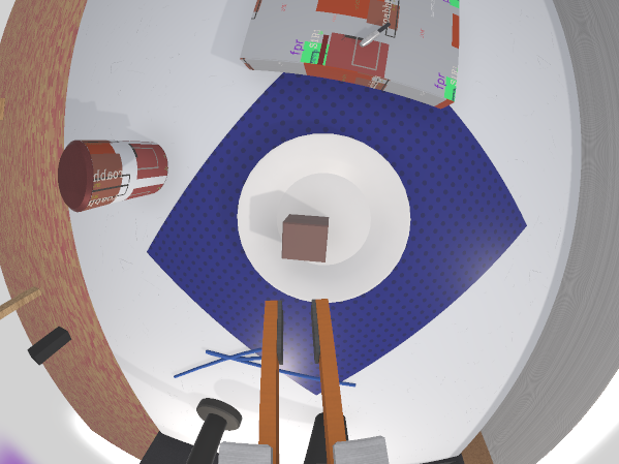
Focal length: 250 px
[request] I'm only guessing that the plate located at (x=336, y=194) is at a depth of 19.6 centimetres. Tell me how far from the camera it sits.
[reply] 24.7 centimetres
